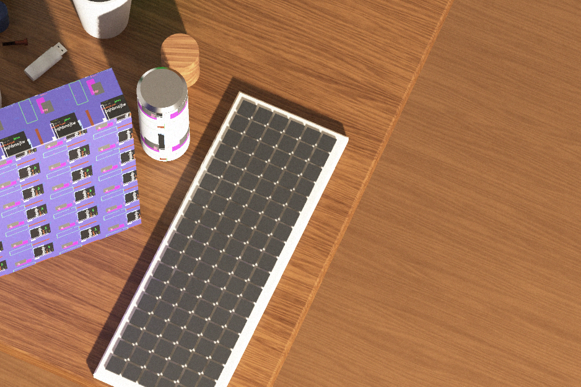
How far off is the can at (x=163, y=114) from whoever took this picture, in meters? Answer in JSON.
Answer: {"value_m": 2.96}
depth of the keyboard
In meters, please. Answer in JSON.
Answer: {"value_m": 3.02}
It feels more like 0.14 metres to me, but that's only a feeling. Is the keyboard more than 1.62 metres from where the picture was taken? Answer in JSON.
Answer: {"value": true}
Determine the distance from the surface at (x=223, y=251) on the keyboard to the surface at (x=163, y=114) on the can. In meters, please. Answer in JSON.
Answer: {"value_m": 0.17}
